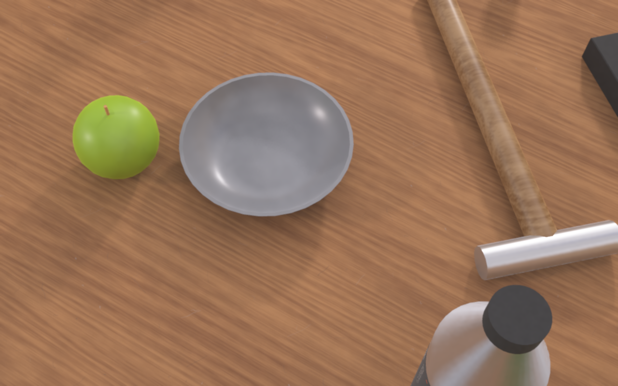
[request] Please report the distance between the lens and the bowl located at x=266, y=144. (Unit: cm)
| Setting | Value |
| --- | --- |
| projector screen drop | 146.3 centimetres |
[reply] around 63.9 centimetres
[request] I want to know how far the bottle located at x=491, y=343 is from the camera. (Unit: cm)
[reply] around 36.1 centimetres
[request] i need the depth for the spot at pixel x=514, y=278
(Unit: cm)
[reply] around 58.2 centimetres
